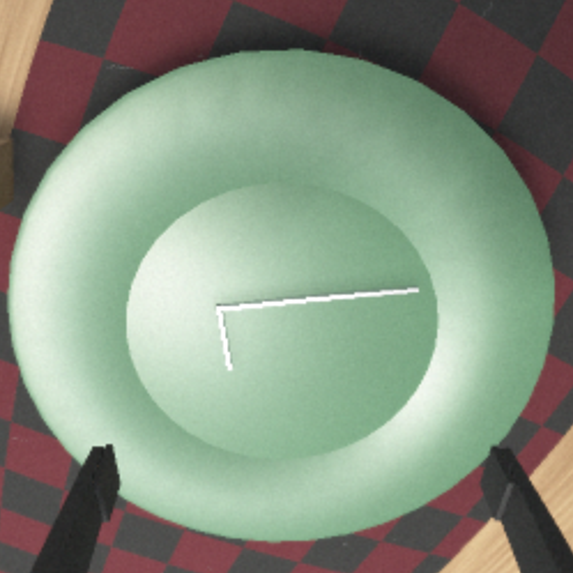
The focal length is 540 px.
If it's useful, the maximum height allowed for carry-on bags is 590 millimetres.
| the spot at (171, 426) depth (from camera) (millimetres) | 255 |
